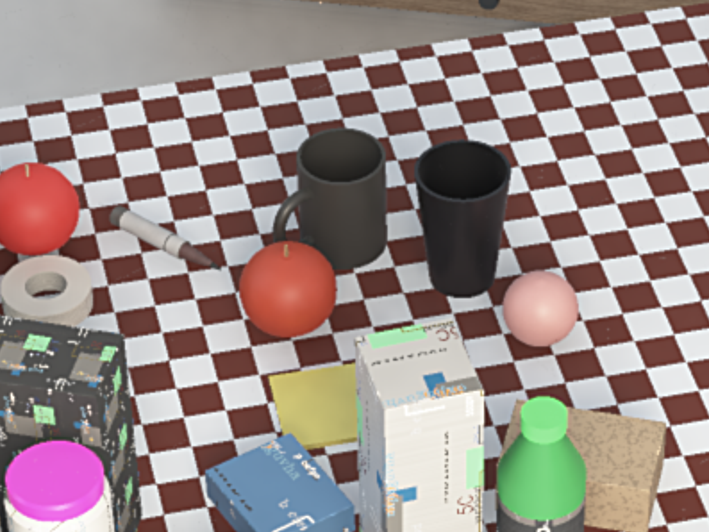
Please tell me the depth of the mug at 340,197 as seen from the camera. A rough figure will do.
I'd say 2.2 meters.
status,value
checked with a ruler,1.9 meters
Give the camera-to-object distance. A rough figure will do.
The camera is 1.9 meters from the mug at 340,197.
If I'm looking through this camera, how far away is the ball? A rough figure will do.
1.9 meters from the camera.
